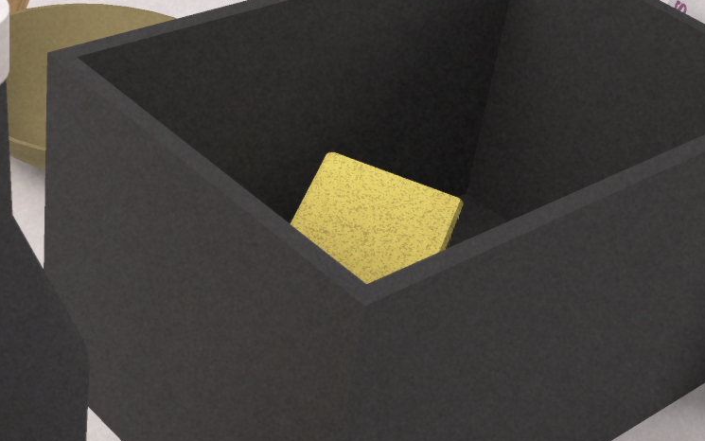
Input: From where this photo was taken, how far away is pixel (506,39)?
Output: About 31.5 in.
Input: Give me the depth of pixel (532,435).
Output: About 25 in.
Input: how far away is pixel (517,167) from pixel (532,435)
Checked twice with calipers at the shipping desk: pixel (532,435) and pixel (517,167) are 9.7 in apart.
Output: 9.7 in.
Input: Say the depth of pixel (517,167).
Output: About 34.9 in.
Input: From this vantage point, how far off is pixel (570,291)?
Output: About 24.8 in.
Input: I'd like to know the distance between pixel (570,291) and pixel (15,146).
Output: About 14.2 in.
